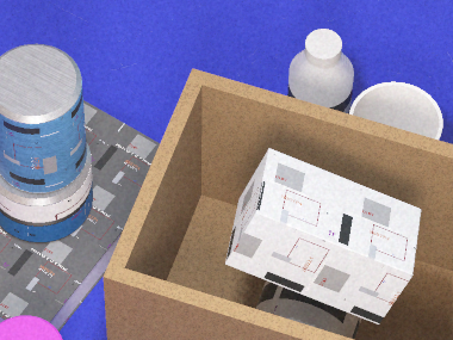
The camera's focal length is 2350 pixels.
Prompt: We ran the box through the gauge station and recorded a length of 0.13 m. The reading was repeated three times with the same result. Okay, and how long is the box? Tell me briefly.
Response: It's 0.13 m long.

